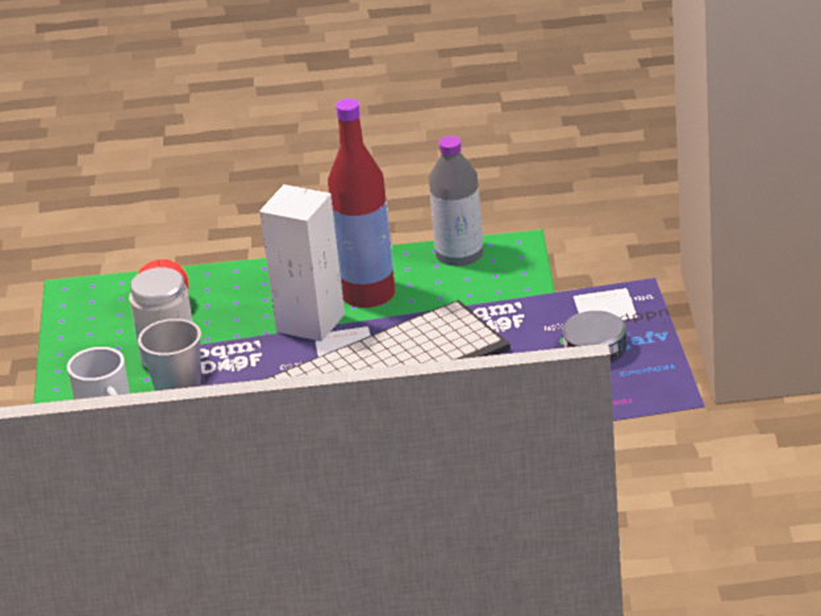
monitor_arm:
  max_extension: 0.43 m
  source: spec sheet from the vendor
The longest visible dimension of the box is 0.21 m.
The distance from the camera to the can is 3.61 m.
